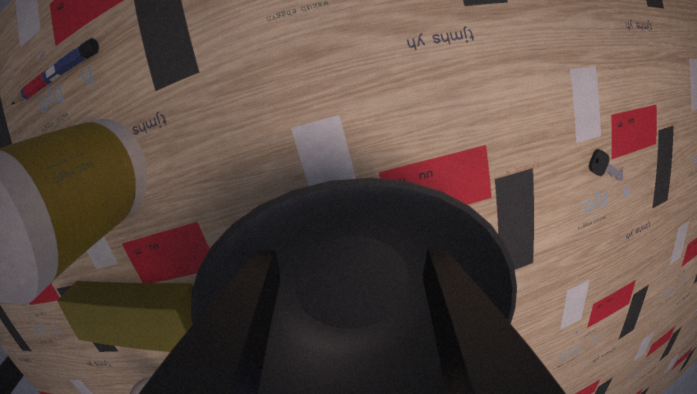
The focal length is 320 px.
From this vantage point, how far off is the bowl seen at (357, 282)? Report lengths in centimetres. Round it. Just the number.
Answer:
20
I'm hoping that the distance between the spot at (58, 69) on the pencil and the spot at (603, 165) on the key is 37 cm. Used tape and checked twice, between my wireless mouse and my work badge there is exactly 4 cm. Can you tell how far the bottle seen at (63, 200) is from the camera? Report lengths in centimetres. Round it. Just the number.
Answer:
10
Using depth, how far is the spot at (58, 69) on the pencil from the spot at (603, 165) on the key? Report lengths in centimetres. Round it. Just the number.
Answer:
38
